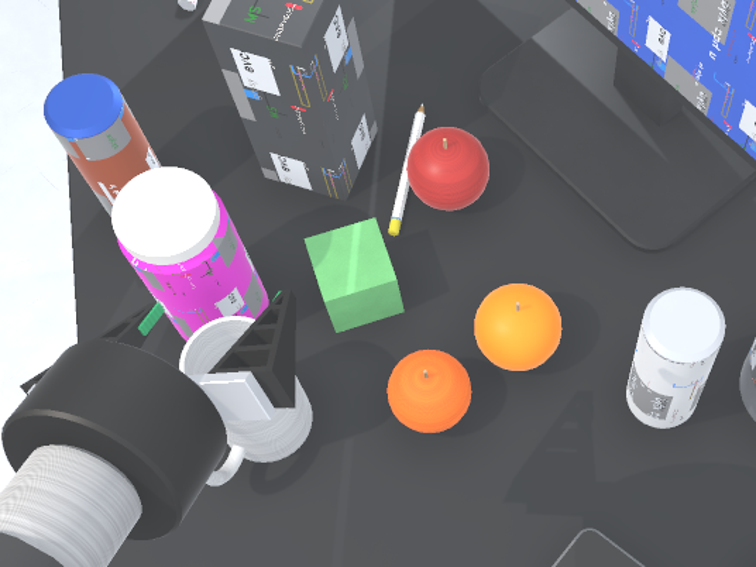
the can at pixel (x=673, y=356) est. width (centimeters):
5
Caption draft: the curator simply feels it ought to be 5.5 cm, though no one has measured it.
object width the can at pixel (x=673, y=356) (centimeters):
5
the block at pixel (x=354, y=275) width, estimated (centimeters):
5.4
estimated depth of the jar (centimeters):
70.5
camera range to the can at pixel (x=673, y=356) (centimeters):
70.6
